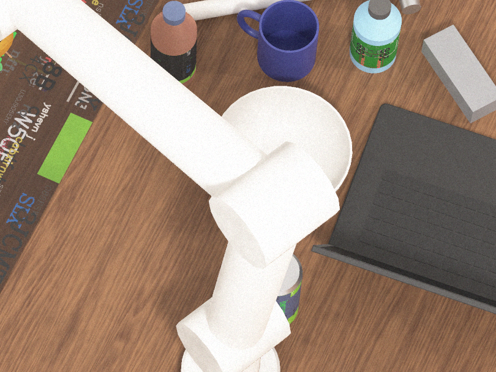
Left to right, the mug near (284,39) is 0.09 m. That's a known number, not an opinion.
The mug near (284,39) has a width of 0.09 m.
